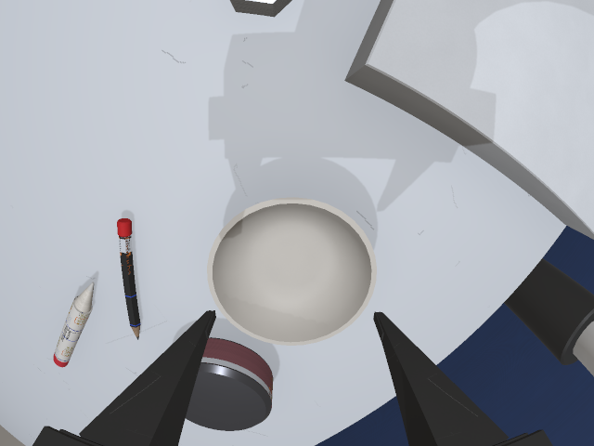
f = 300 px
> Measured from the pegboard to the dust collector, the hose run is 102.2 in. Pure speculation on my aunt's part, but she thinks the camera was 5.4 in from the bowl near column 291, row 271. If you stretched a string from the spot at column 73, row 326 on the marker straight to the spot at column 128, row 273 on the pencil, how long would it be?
The spot at column 73, row 326 on the marker and the spot at column 128, row 273 on the pencil are 3.3 in apart.
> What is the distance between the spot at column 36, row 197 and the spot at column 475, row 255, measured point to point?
Measured in 3D, the distance from the spot at column 36, row 197 to the spot at column 475, row 255 is 13.1 in.
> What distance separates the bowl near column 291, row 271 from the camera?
In camera coordinates, the bowl near column 291, row 271 has a depth of 7.1 in.
